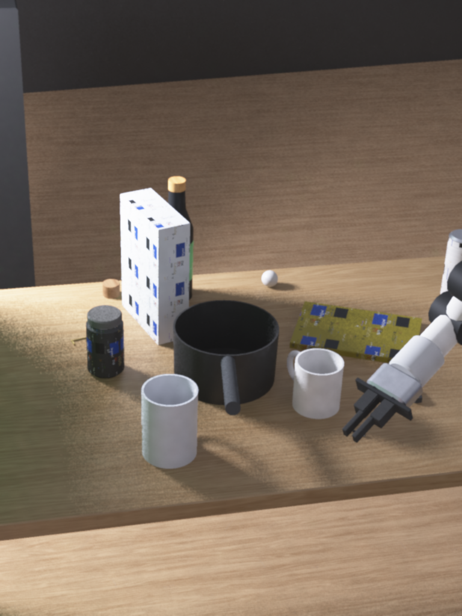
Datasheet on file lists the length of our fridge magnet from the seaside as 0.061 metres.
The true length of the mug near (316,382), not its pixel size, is 0.1 metres.
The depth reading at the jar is 1.8 metres.
